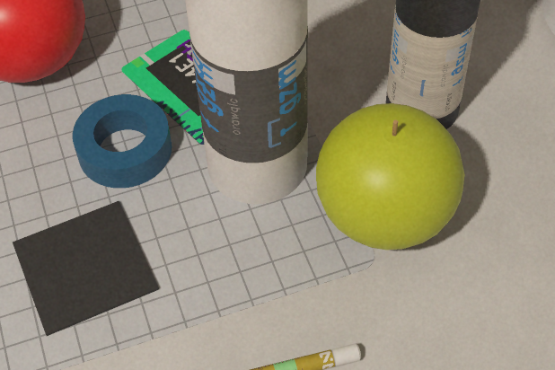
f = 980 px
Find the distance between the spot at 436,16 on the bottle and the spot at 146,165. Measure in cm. 18.6
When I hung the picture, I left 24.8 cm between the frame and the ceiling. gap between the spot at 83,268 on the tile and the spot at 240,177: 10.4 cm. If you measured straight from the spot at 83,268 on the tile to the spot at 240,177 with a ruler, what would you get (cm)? 10.4
